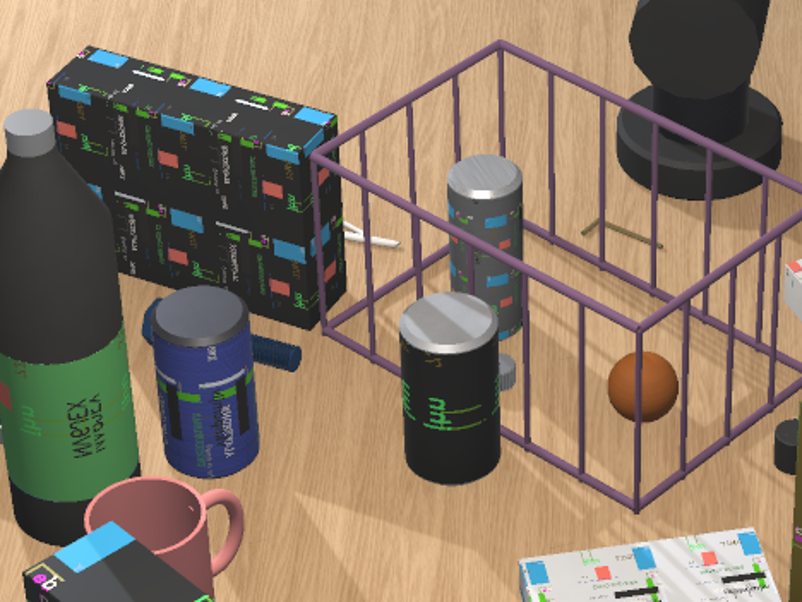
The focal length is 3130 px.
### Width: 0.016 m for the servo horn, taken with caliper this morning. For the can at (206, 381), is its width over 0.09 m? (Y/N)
N

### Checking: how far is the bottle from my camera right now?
1.98 m

